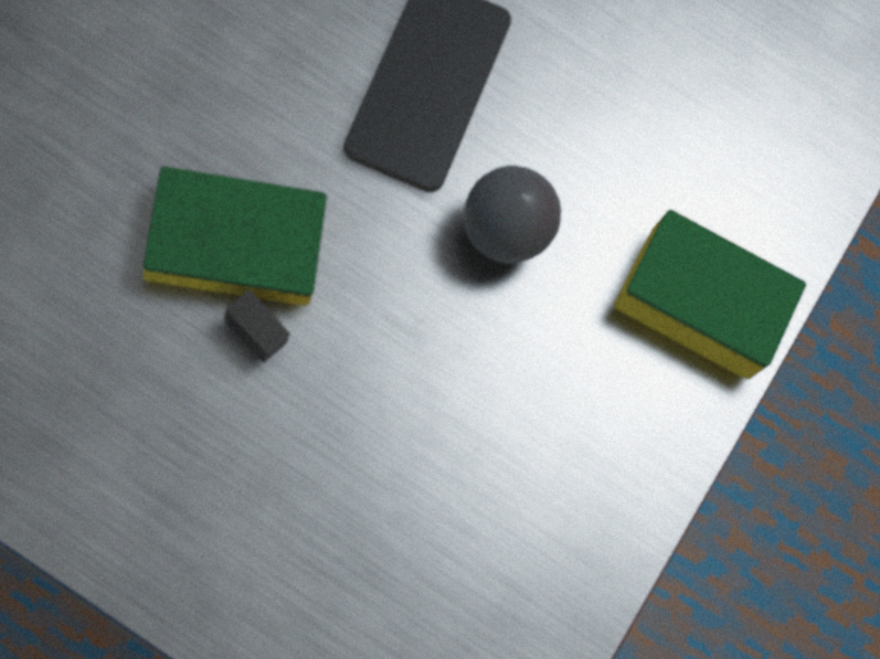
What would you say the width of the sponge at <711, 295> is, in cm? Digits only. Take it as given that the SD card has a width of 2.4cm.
7.8
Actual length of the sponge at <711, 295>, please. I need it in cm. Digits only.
11.1
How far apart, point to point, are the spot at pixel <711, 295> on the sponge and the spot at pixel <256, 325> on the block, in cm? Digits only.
30.7
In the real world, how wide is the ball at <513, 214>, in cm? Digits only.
6.4
